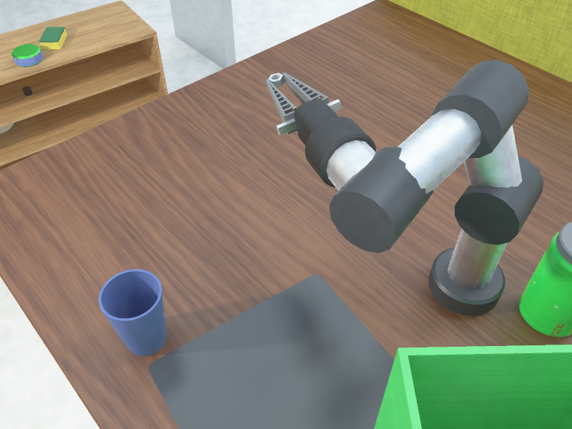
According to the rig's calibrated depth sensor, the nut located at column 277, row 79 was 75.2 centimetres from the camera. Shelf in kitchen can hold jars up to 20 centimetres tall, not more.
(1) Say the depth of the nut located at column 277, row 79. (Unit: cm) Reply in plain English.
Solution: The camera is 75.2 centimetres from the nut located at column 277, row 79.
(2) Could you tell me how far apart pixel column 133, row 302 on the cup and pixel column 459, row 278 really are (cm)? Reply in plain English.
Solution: I get 43.7 centimetres.
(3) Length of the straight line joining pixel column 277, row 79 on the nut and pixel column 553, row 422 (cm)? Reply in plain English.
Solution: Straight line: 53.6 centimetres.
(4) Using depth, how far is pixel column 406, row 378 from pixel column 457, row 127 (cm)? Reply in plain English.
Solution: It comes to 26 centimetres.
